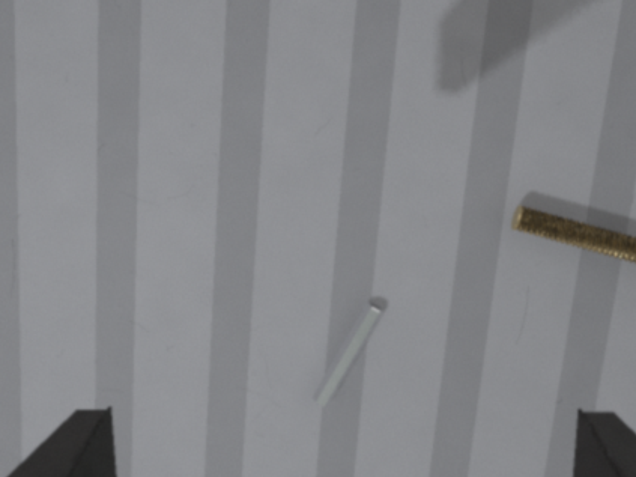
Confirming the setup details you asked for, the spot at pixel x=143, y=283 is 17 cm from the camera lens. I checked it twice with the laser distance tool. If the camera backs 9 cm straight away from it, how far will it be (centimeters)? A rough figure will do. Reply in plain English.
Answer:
Going by the figure you gave, it's 26 cm.
